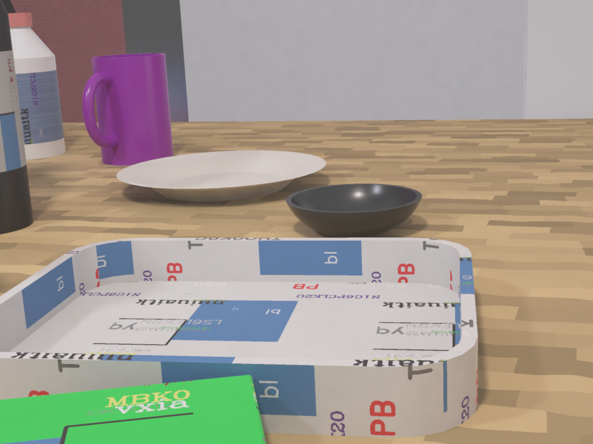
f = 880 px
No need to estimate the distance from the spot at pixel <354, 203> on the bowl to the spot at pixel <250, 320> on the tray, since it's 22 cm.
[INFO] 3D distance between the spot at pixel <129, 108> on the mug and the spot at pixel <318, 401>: 62 cm
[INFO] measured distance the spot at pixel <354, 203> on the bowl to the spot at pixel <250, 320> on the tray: 22 cm
